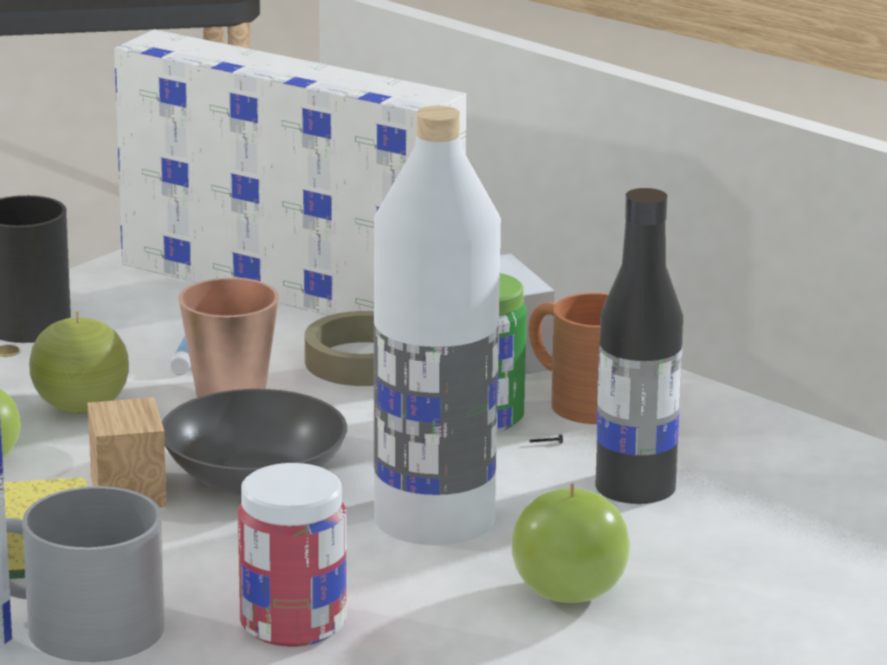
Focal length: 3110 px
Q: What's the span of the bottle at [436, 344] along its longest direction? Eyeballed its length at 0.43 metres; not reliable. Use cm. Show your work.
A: Depth ≈ 217.3 cm
Edge pixels: (437, 106), (437, 545)
Span in pixels = 545 - 106 = 439 px
Actual span = depth × span in pixels / focal length = 217.3 × 439 / 3110 = 30.7 cm
